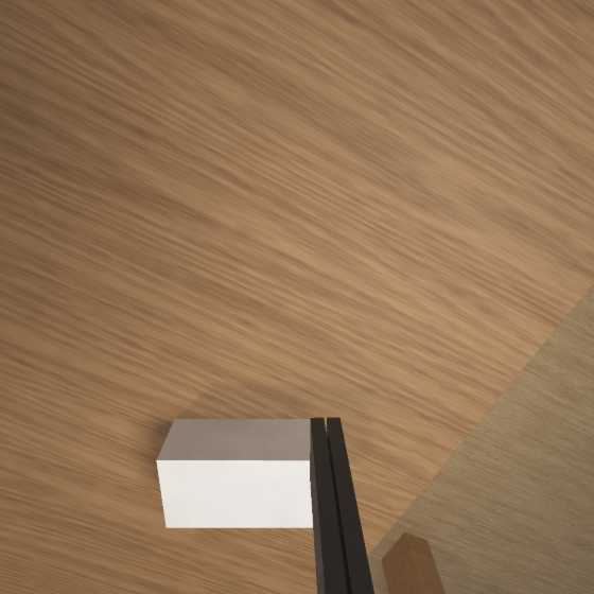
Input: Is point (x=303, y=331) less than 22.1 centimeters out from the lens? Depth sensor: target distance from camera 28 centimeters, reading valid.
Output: No
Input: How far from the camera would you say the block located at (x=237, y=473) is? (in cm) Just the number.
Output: 26.9
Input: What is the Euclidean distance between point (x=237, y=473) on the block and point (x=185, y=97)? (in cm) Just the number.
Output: 24.2
